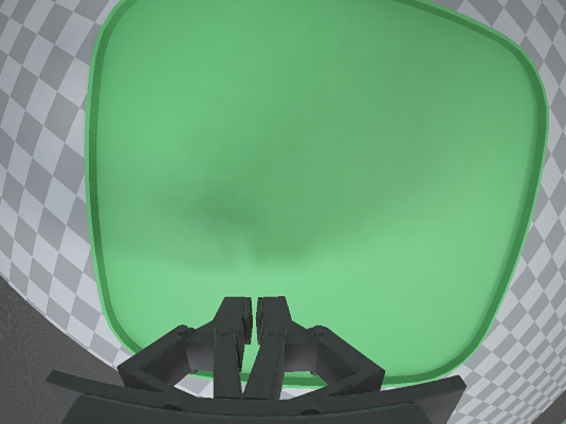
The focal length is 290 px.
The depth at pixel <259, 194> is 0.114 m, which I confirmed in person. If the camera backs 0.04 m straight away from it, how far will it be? 0.154 m
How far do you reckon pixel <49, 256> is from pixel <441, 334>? Roughly 0.227 m
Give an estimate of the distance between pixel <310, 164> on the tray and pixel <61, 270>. Roughly 0.144 m
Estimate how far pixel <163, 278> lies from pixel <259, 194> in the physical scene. Roughly 0.061 m
